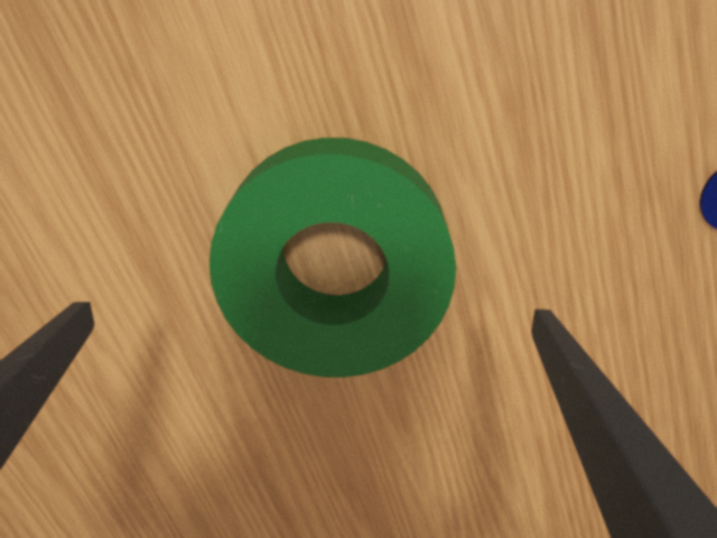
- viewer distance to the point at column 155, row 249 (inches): 7.5
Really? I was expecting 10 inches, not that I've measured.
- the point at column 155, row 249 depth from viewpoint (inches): 7.5
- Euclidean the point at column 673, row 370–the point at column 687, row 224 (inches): 2.1
